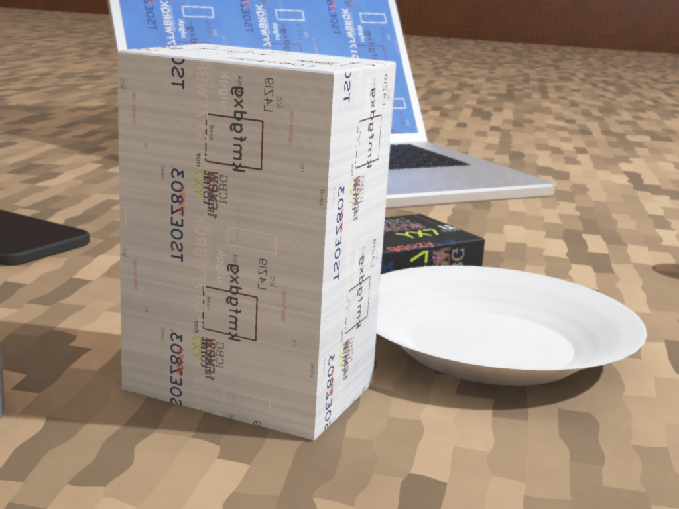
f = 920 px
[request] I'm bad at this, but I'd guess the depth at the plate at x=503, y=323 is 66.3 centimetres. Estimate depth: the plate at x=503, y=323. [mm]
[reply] 507 millimetres.
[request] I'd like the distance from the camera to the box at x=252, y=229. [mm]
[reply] 362 millimetres.
